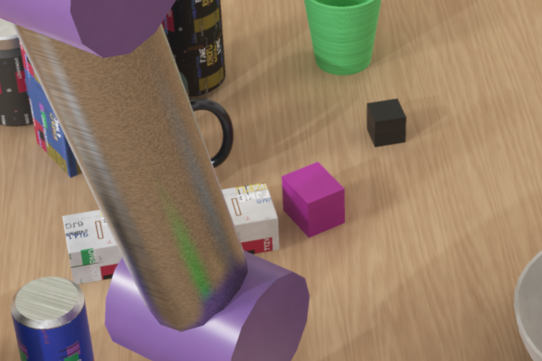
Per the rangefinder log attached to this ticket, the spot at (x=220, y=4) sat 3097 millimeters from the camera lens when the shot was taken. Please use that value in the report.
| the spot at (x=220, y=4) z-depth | 3097 millimeters |
